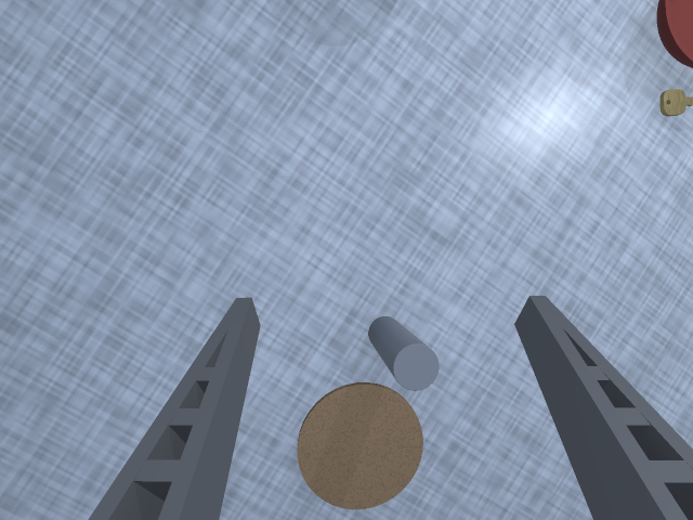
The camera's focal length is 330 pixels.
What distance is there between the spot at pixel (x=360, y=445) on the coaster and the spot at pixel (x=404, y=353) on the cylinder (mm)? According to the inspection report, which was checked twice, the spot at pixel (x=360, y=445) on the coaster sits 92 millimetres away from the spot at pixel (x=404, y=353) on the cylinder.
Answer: 92 millimetres
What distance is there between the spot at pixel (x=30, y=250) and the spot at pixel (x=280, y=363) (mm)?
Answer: around 146 millimetres
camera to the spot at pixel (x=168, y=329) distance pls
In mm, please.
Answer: around 185 millimetres
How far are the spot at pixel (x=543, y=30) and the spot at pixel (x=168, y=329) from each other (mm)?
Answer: around 286 millimetres
